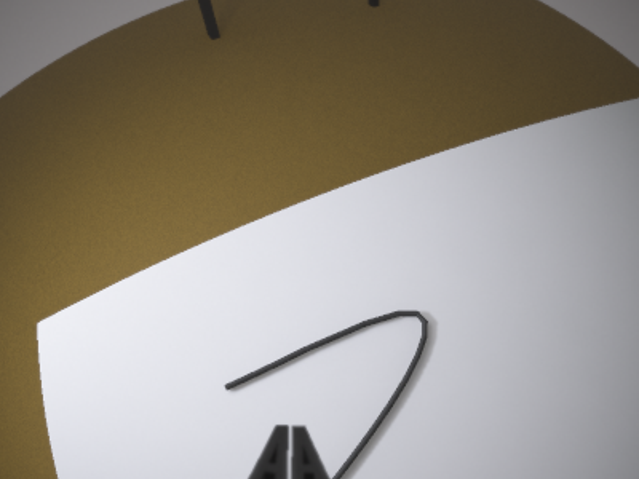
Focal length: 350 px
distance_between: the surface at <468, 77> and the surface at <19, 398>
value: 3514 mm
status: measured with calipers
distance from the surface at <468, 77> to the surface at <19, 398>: 3514 mm
